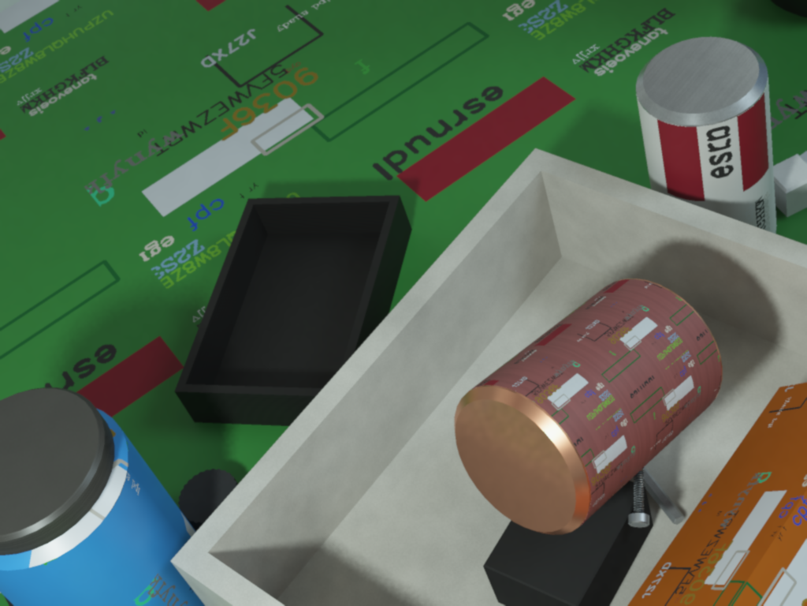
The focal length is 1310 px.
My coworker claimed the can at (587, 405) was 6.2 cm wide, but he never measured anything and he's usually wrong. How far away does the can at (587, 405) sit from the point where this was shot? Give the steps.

Physical span ~ 7.2 cm
Edge pixels: (532, 341), (646, 464)
Apparent span = sqrt((646 - 532)**2 + (464 - 341)**2) = 168 px
Depth = focal length * physical span / apparent span = 1310 * 7.2 / 168 = 56.1 cm
